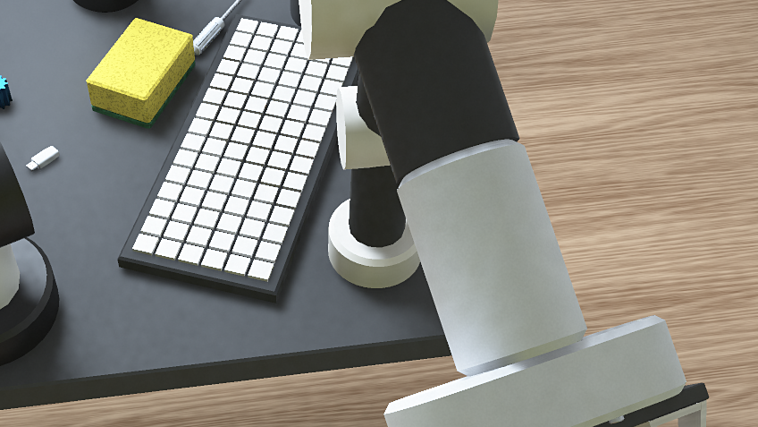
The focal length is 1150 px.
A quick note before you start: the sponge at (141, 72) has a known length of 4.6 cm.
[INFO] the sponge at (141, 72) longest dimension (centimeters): 4.6
